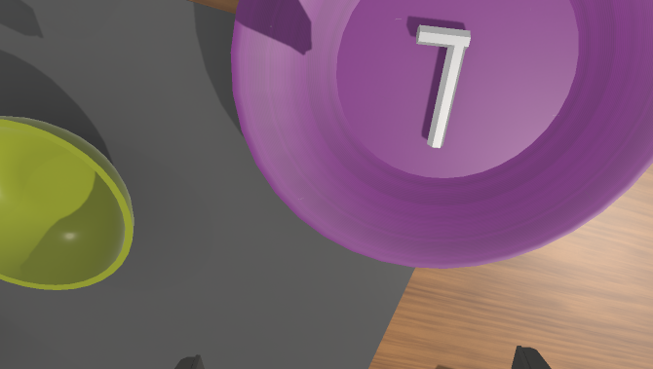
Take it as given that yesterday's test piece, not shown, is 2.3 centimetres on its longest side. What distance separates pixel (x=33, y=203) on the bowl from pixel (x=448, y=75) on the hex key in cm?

That's roughly 19.1 centimeters.

